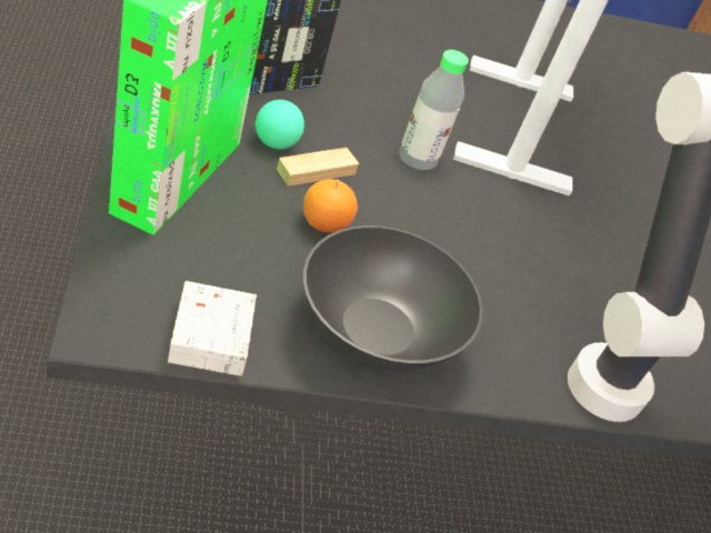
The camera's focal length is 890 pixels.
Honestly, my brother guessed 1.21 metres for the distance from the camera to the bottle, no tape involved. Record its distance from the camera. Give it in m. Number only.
1.09
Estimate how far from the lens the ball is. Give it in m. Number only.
1.077
